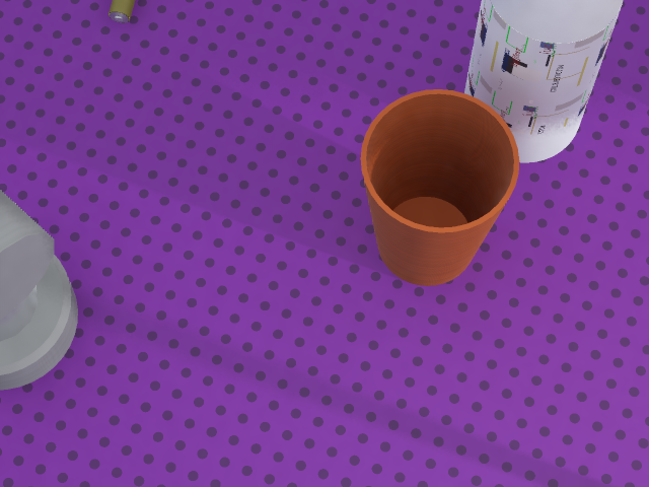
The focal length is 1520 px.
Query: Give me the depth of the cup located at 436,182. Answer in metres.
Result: 0.932
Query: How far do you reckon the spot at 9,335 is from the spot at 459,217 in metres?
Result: 0.282
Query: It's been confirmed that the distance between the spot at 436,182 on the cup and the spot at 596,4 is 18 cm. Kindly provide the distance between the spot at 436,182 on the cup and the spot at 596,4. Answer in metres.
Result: 0.18
